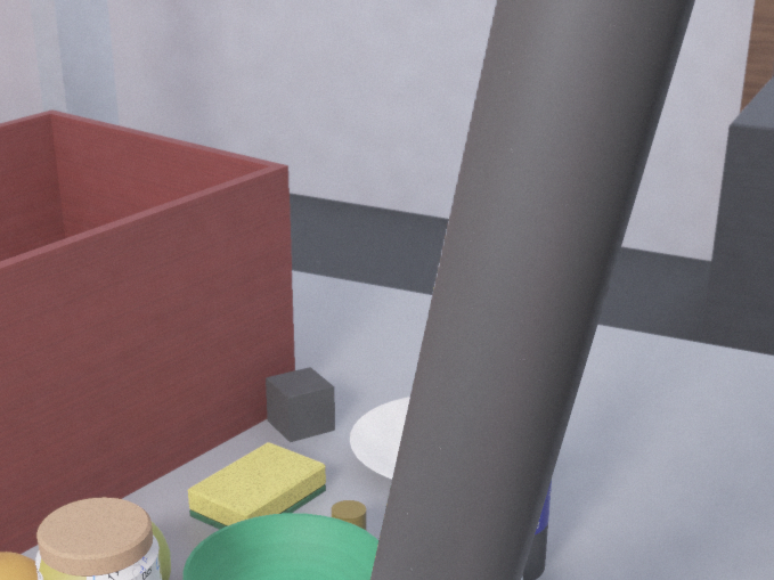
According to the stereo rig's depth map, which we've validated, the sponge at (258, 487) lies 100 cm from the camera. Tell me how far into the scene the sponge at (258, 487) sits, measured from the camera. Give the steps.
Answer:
Depth ≈ 100.0 cm (as stated)
There's nothing to calculate: the depth is 100.0 cm.
